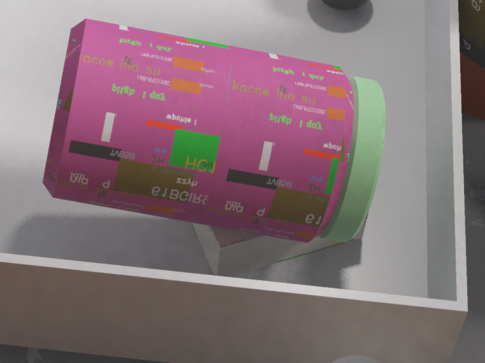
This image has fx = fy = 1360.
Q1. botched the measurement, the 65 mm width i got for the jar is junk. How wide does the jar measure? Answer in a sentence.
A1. For the jar, the width is 82 mm.

